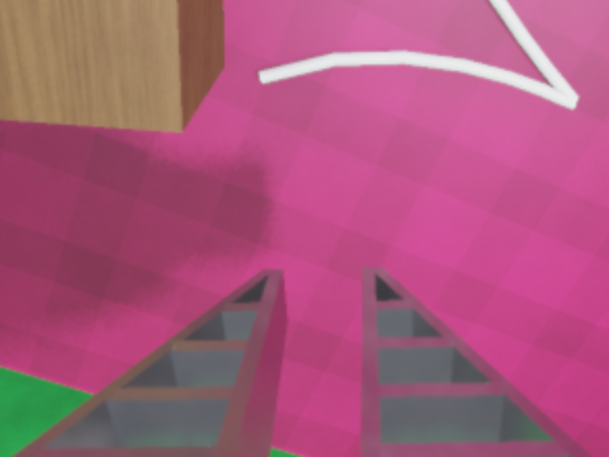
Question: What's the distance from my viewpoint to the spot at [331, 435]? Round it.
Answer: About 0.27 m from the camera.

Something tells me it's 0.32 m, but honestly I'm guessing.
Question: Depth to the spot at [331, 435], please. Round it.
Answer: Maybe 0.27 m.

